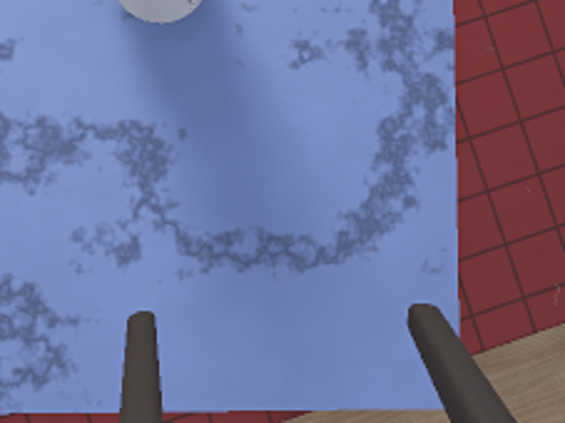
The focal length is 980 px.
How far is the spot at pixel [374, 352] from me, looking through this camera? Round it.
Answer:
About 55 cm.
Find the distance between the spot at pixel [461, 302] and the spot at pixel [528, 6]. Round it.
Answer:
About 17 cm.
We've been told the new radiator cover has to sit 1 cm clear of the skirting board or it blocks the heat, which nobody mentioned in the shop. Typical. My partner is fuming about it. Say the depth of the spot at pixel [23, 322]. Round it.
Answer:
About 51 cm.
